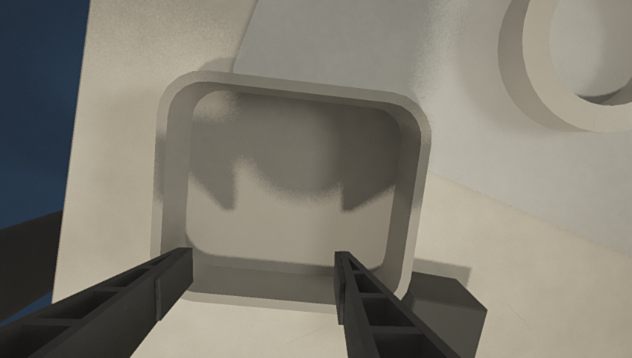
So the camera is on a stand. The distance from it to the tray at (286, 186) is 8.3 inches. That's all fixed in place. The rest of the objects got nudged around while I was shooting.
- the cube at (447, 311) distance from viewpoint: 7.3 inches
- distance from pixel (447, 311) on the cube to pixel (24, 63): 46.2 inches
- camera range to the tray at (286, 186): 8.3 inches
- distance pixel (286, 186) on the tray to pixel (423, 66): 4.4 inches
